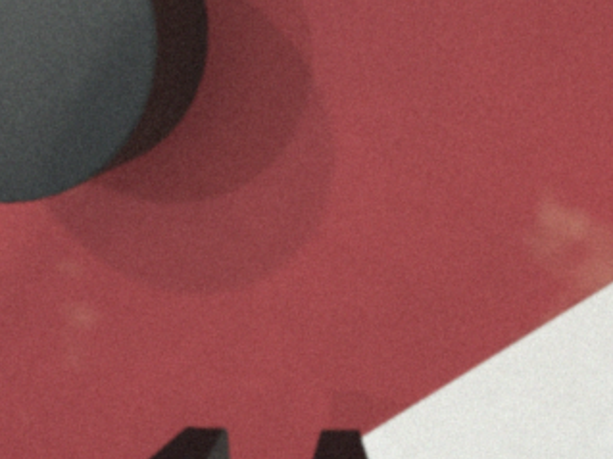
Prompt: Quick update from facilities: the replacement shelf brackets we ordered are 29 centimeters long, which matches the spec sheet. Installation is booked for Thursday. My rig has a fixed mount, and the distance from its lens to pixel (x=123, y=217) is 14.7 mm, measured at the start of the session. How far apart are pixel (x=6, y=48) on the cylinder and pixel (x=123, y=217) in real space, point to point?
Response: 3.9 centimeters

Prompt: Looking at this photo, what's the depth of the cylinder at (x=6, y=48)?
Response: 11.6 centimeters

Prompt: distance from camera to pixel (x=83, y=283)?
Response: 15.2 centimeters

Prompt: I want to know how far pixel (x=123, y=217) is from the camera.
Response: 14.7 mm can't be right. It looks like about 14.7 centimeters.

